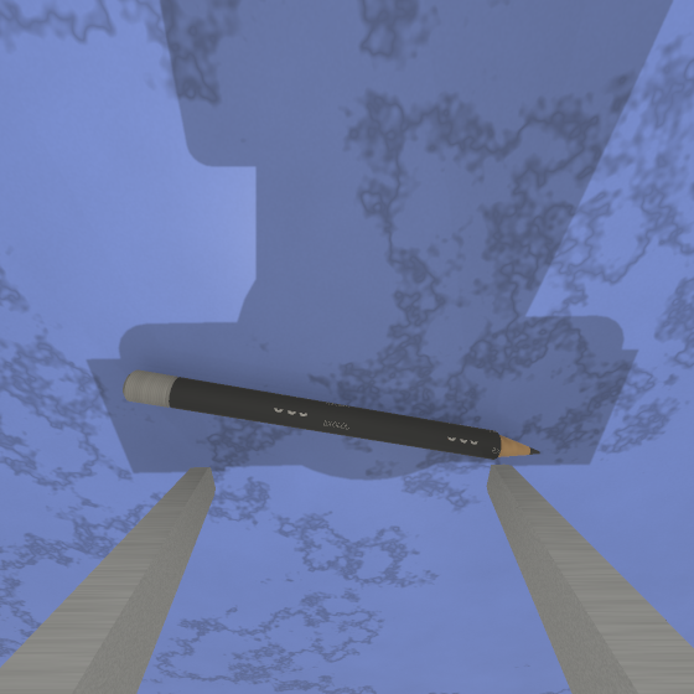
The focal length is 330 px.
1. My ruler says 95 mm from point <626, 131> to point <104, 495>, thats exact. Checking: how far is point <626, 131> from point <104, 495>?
95 mm
